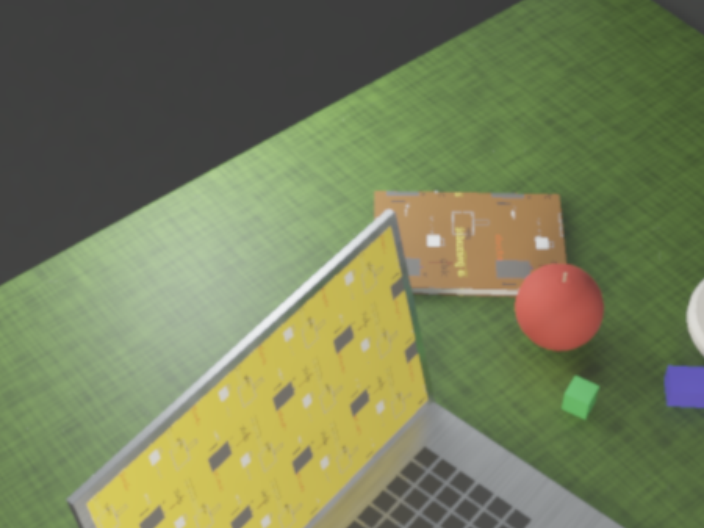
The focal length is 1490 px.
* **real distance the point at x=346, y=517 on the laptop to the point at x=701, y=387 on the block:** 33.6 centimeters
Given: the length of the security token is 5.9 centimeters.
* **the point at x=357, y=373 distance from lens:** 121.9 centimeters
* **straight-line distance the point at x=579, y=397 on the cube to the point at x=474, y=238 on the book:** 21 centimeters
